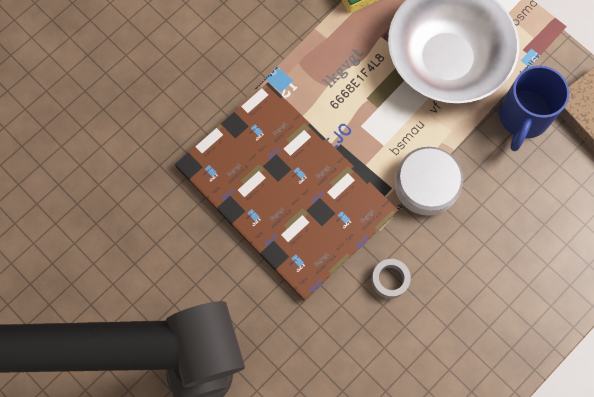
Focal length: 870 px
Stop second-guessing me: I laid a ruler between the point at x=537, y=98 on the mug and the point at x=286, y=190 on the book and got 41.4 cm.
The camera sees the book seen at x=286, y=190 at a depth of 128.9 cm.
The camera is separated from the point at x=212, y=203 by 128.6 cm.
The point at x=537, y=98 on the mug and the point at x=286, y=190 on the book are 41.4 cm apart.
